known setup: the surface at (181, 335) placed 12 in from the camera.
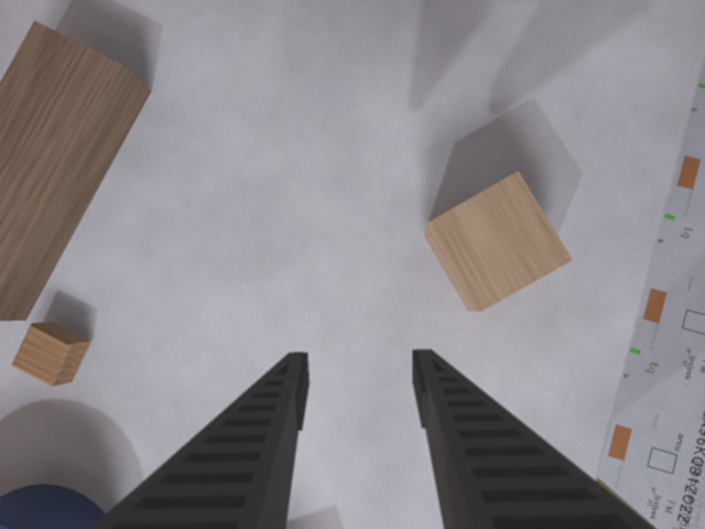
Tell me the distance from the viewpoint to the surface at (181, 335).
12 in
